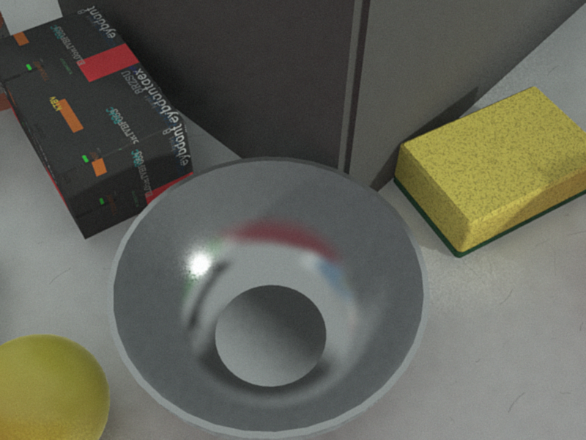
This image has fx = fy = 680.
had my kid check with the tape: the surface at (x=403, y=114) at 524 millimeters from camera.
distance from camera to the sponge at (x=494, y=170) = 536 millimeters
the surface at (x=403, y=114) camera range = 524 millimeters
